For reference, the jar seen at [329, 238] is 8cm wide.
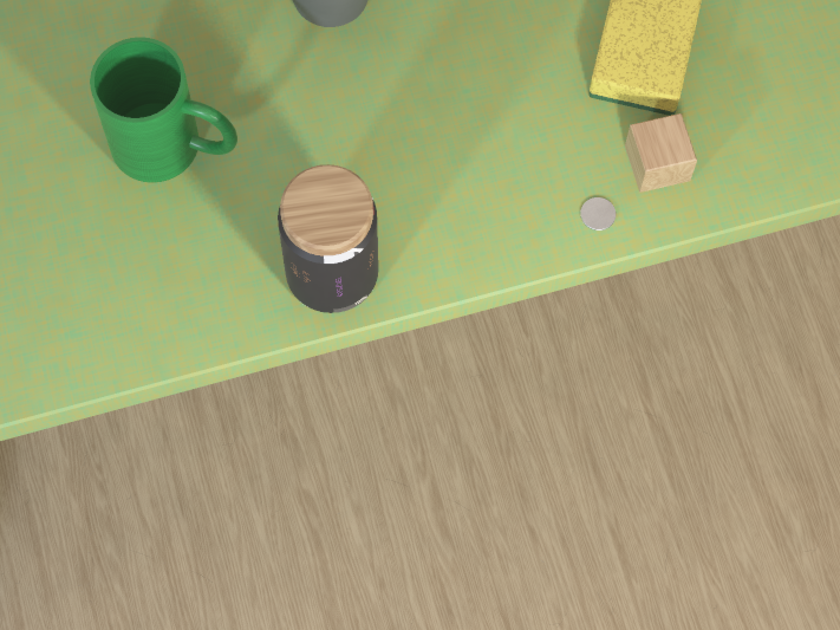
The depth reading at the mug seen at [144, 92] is 176cm.
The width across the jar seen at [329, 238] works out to 8cm.
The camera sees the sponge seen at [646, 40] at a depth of 177cm.
